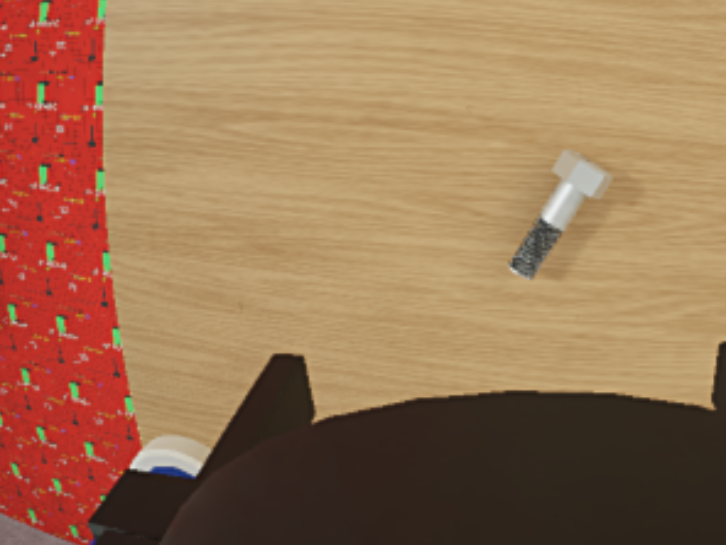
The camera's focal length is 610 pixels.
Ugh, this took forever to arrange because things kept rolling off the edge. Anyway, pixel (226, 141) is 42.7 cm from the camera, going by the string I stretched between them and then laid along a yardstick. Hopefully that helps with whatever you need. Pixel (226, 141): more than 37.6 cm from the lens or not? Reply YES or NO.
YES

